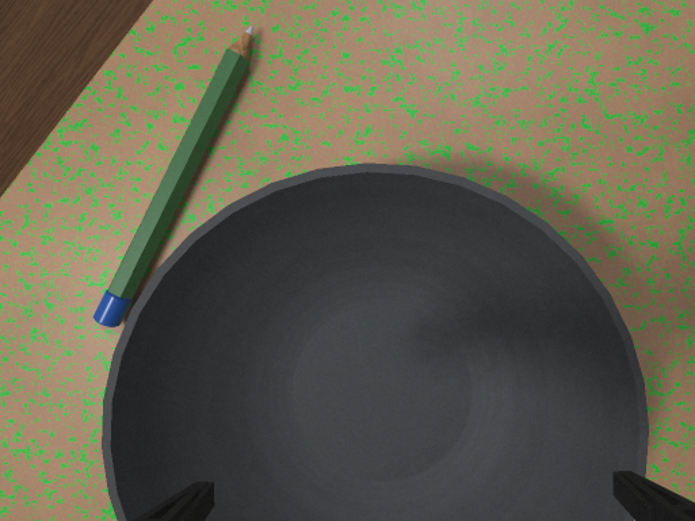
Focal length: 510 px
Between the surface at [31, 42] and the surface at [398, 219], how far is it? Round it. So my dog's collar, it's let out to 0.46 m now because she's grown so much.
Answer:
1.22 m.
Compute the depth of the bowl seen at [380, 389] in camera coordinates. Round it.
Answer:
0.22 m.
